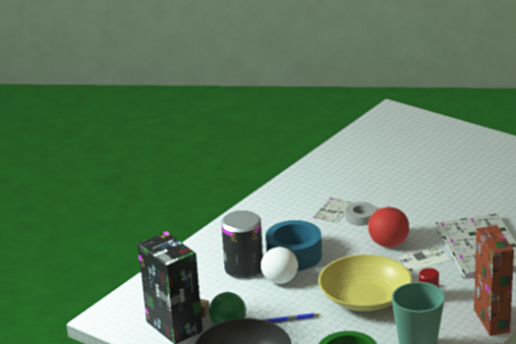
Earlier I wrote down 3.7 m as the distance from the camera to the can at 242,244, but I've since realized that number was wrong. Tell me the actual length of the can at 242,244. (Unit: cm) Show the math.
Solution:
Distance from the camera: about 283.9 cm
Endpoints: (240, 210), (244, 278)
Span in the image = sqrt((244 - 240)^2 + (278 - 210)^2) = 68 px
Focal length: about 1540 px
Actual span = distance from the camera * span in the image / focal length = 283.9 * 68 / 1540 = 12.5 cm
